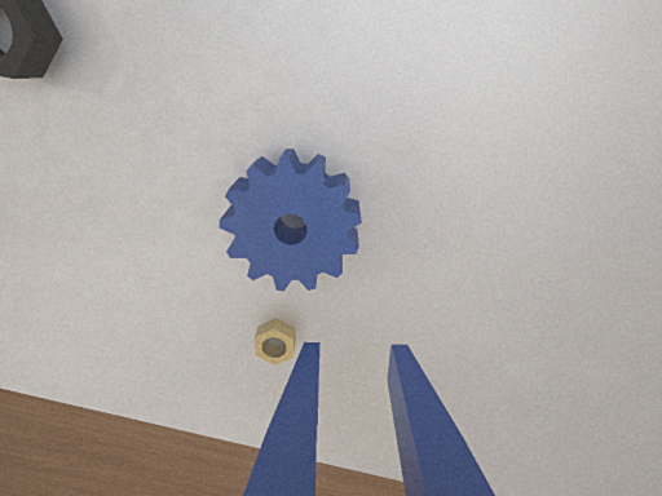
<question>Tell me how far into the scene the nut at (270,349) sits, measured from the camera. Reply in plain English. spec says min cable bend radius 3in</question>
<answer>The distance between the lens and the nut at (270,349) is 8.6in.</answer>
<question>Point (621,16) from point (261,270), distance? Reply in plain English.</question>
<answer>Point (621,16) and point (261,270) are 6.8in apart.</answer>
